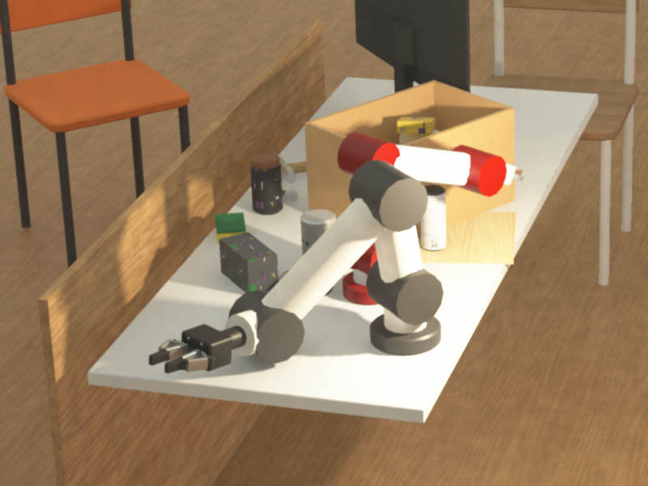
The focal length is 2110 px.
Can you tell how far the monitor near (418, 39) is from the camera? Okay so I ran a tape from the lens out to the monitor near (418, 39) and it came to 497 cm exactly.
497 cm
